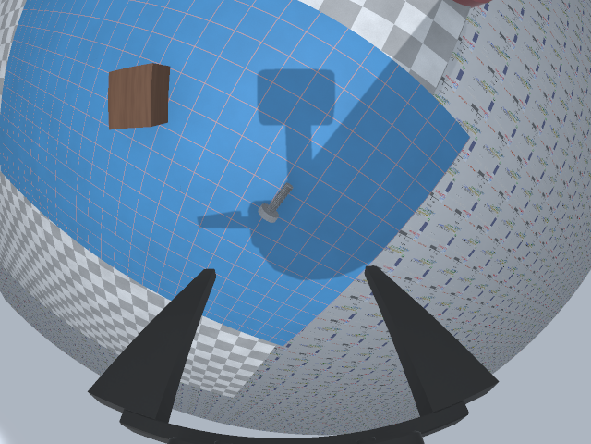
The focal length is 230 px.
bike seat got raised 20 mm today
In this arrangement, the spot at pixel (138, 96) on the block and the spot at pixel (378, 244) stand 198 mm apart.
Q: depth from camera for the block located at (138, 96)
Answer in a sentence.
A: In camera coordinates, the block located at (138, 96) has a depth of 103 mm.
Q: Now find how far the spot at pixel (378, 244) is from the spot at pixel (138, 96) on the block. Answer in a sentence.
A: The 3D distance between the spot at pixel (138, 96) on the block and the spot at pixel (378, 244) comes to 198 mm.
